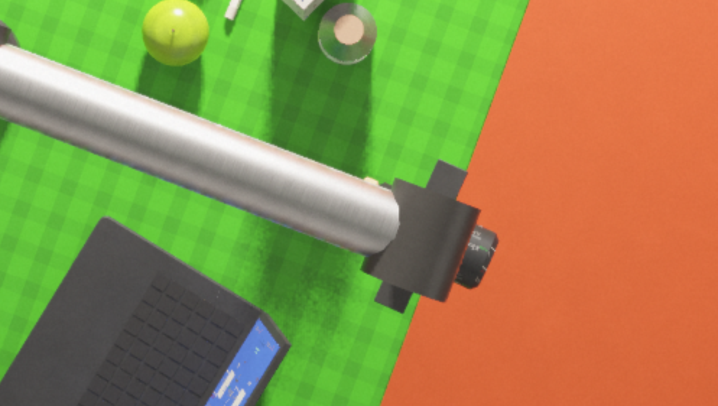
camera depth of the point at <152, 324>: 2.22 m
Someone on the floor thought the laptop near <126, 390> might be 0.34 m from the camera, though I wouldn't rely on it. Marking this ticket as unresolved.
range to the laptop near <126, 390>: 2.22 m
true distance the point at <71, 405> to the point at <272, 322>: 0.25 m
